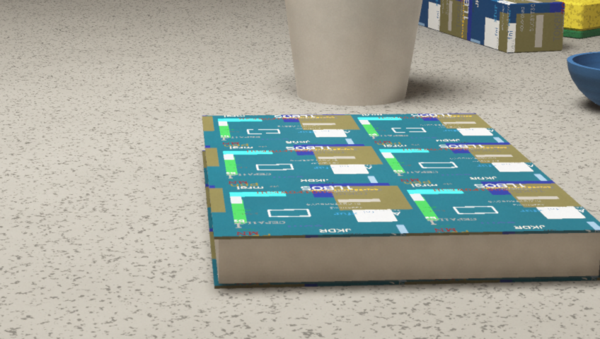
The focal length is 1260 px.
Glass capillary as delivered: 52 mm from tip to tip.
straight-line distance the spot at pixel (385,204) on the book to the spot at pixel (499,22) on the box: 490 mm.
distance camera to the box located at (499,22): 904 mm.
